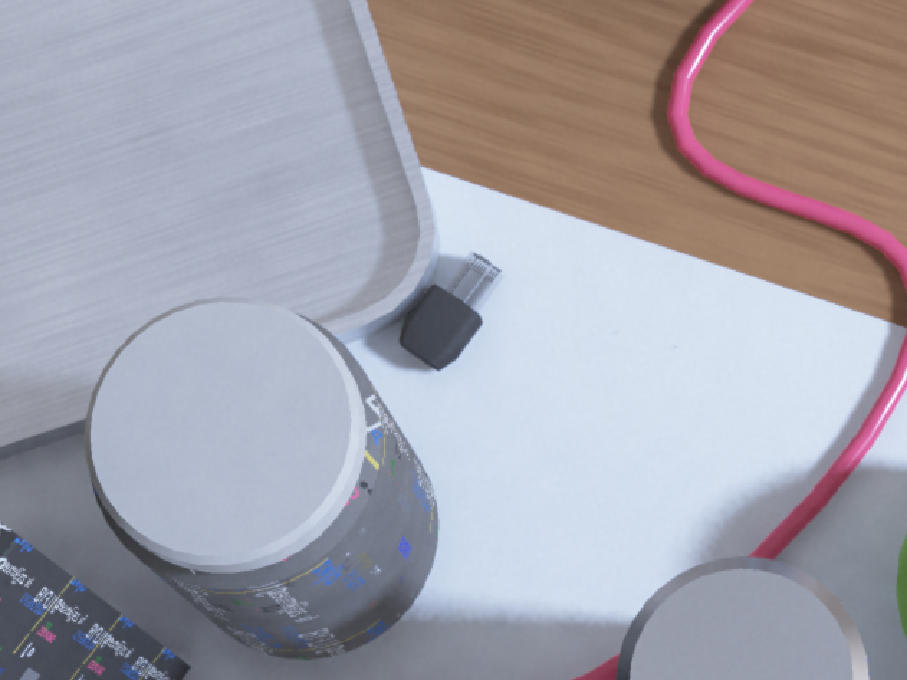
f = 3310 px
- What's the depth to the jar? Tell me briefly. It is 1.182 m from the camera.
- Along the camera's viewing axis, the jar is 1.182 m out.
